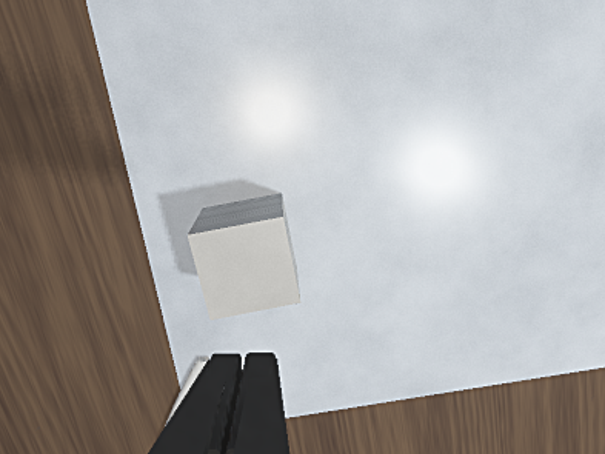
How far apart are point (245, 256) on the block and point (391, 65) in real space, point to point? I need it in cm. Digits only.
11.9

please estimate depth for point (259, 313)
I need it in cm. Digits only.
26.1

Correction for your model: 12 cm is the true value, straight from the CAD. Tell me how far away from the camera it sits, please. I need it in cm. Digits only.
12

